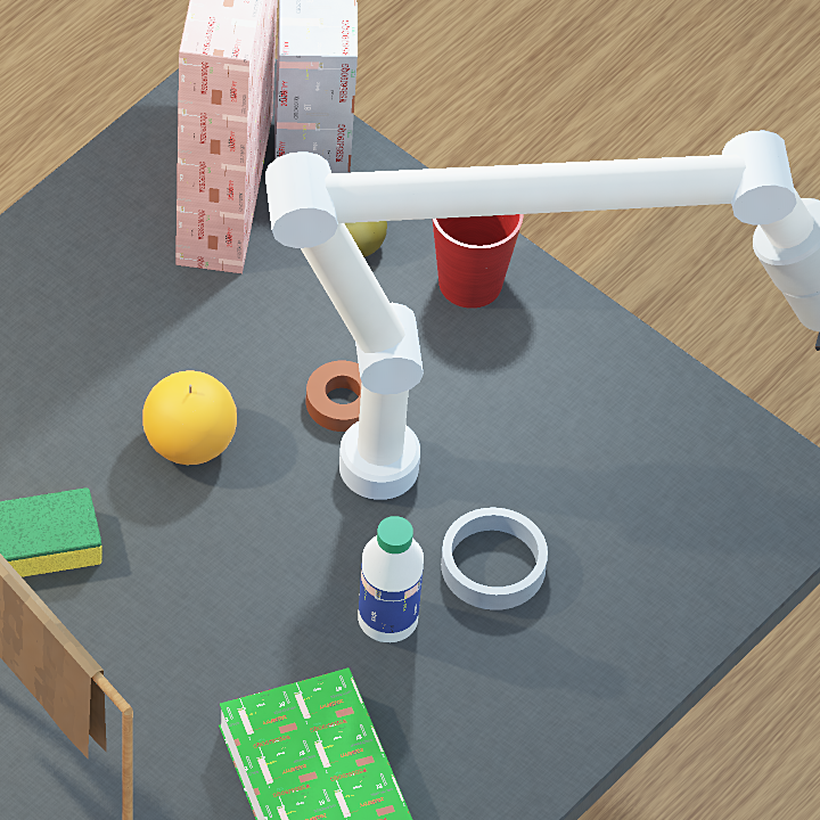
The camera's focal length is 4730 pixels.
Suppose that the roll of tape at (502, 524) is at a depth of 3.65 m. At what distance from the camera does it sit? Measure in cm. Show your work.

Distance from the camera ≈ 365.0 cm (as stated)
Answer: 365.0 cm
